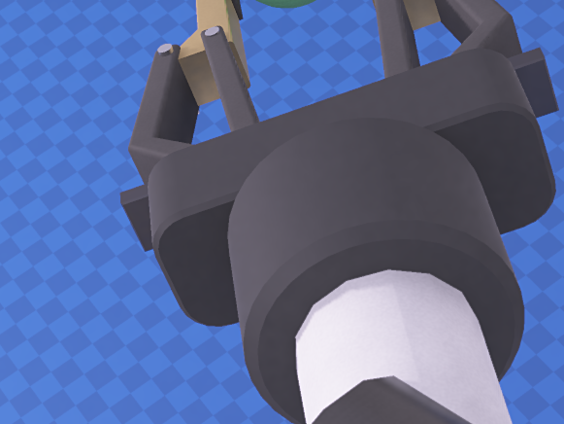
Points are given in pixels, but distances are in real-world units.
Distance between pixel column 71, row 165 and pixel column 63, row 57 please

It comes to 168mm.

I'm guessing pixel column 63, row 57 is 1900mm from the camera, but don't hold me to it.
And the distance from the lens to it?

I'd say 1983mm.

